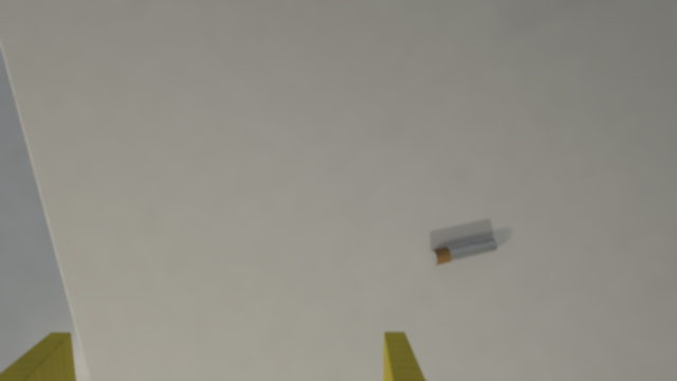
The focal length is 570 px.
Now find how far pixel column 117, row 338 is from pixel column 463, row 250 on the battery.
23 cm

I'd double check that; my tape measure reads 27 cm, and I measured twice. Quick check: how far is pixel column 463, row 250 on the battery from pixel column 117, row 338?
27 cm

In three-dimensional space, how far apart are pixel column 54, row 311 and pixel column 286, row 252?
98.6 cm

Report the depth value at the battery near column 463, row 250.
45.3 cm

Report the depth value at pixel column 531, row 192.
48.1 cm

